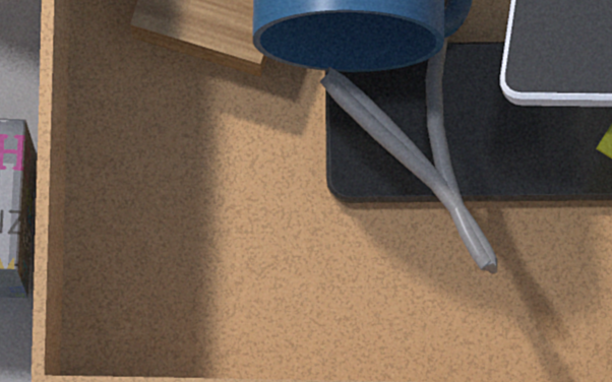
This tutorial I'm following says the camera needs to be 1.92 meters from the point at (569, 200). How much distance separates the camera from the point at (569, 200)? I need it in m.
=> 2.01
